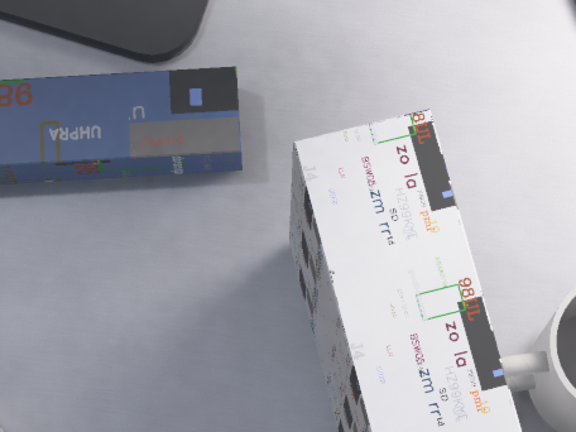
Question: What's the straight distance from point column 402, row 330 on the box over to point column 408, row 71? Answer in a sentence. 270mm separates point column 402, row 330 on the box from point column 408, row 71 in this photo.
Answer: From point column 402, row 330 on the box to point column 408, row 71 it is 270mm.

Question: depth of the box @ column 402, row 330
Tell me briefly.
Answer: The camera depth at the box @ column 402, row 330 is 901mm.

